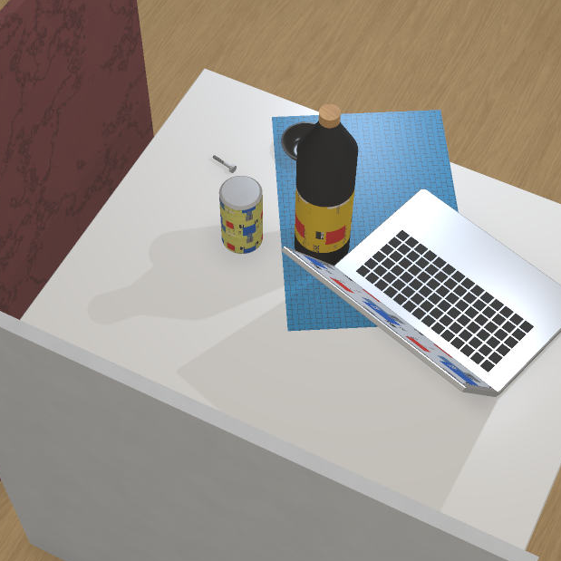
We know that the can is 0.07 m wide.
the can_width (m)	0.07
